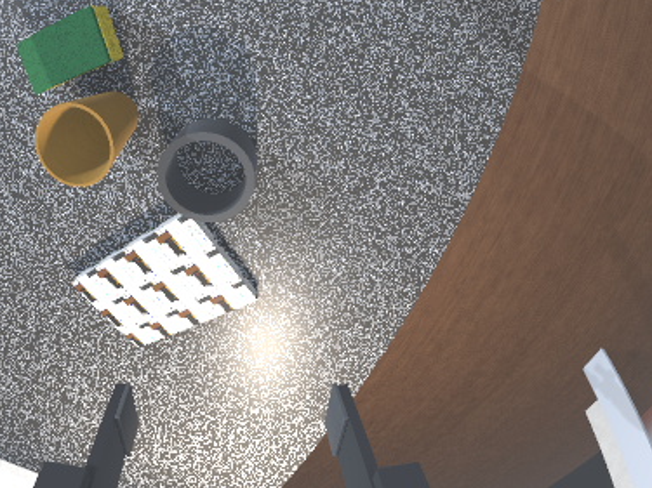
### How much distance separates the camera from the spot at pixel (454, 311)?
Approx. 1456 mm.

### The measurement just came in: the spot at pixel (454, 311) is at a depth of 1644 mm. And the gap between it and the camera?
1644 mm.

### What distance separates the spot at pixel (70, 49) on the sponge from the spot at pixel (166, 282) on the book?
Approx. 330 mm.

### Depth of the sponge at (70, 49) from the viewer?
Approx. 276 mm.

